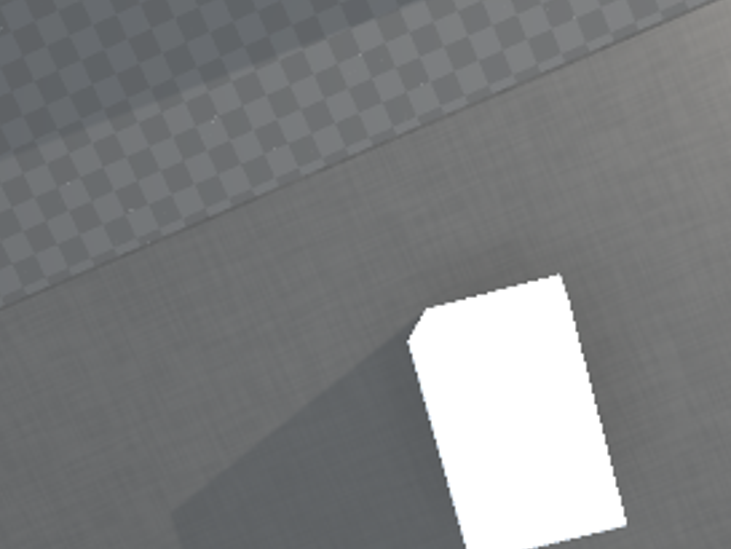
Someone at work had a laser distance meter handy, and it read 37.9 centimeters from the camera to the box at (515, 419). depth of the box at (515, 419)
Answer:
37.9 centimeters.
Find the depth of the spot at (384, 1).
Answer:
Approximately 122 centimeters.
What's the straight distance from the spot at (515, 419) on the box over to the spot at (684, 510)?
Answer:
Approximately 12.7 centimeters.
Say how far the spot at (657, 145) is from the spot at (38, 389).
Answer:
Approximately 30.1 centimeters.
